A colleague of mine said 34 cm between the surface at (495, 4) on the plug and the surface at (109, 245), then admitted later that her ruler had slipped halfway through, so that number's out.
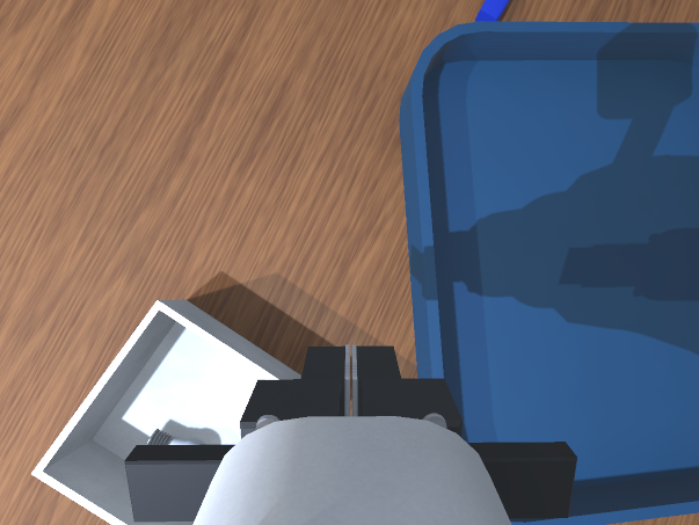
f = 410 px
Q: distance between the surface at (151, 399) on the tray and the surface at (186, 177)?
14.2 cm

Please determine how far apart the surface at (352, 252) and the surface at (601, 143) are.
19.8 cm

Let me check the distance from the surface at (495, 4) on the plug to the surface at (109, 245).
30.8 cm

